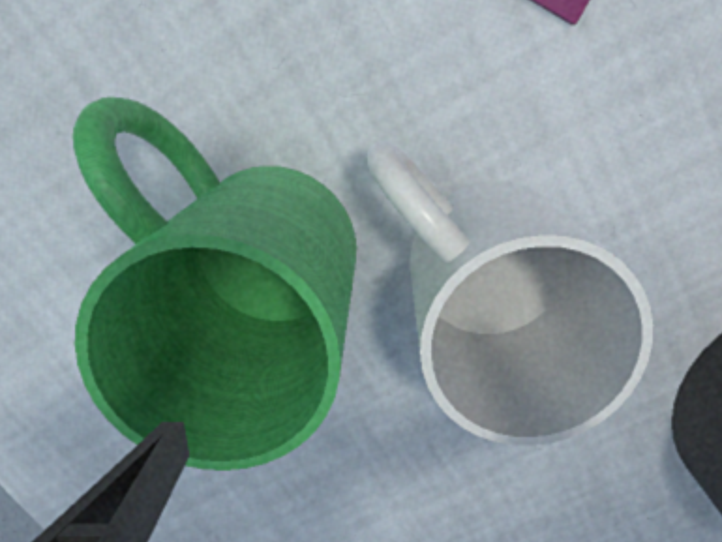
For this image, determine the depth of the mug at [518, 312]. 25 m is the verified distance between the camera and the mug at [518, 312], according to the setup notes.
About 24.9 cm, going by the photo. Is 25 m a typo?
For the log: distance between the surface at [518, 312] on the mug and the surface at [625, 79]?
9.6 cm
